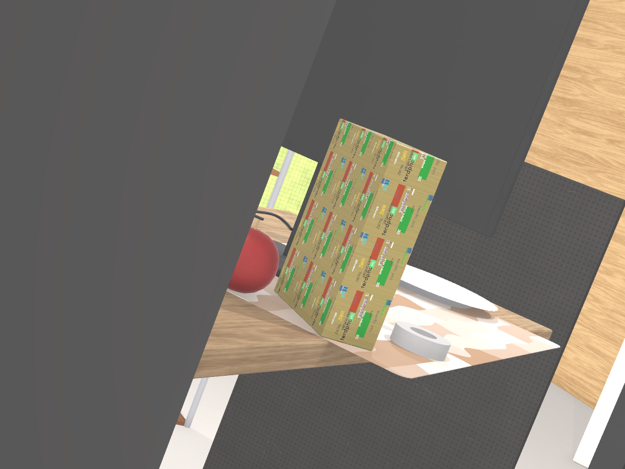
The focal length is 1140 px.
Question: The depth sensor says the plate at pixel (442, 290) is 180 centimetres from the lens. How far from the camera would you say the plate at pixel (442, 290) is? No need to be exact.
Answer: 180 centimetres

